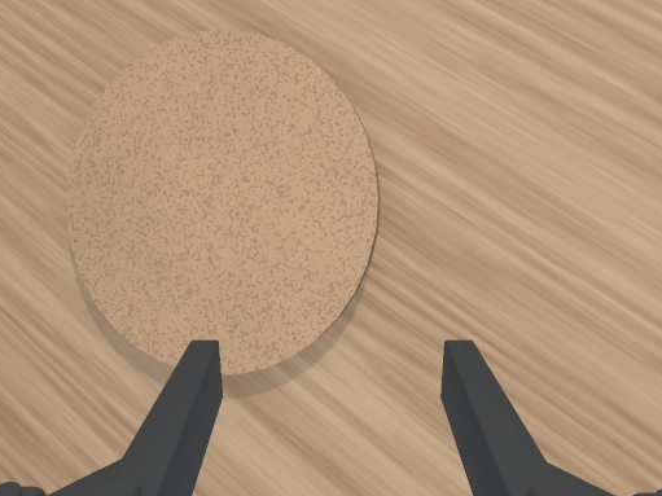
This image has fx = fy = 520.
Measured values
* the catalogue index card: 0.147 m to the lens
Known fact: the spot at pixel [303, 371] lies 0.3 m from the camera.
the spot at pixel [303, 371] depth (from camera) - 0.3 m
